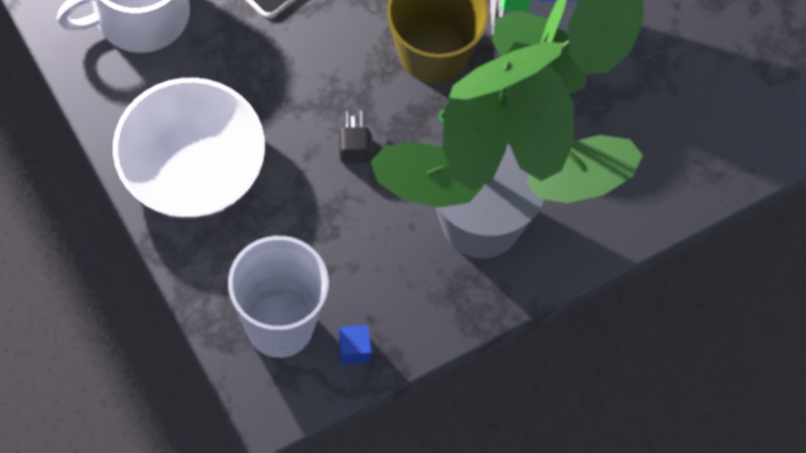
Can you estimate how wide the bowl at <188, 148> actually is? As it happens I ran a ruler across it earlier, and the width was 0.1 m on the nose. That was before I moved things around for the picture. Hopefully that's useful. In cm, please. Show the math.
Real size ≈ 10.0 cm (from the question)
No estimate is needed, so the answer is 10.0 cm.
